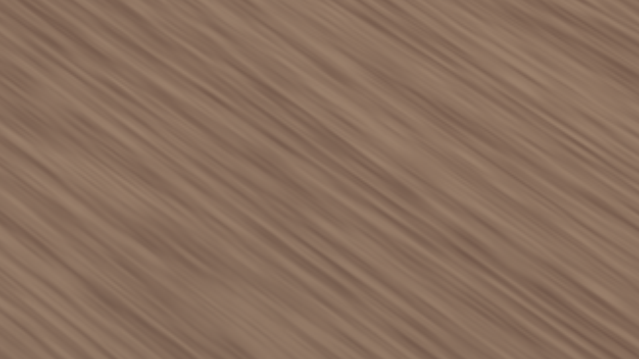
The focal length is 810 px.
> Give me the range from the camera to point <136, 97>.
22.6 cm
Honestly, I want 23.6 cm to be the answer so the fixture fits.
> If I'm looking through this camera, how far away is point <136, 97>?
22.6 cm
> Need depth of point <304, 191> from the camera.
22.5 cm
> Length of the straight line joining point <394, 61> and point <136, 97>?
7.7 cm
